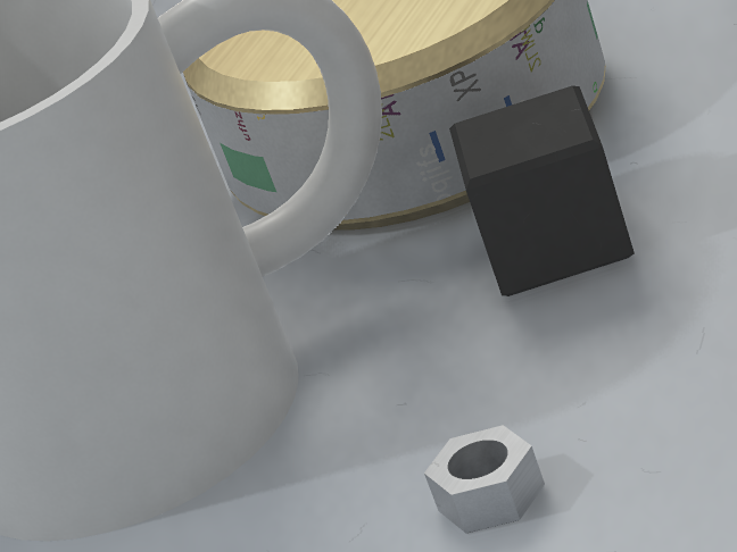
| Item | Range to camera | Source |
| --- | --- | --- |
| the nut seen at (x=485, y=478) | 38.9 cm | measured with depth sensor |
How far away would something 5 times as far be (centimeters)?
194.5 cm

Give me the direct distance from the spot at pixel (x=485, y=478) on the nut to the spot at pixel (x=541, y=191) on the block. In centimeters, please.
7.1 cm

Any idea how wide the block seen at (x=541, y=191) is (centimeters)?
2.6 cm

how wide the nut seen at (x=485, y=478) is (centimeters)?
1.8 cm

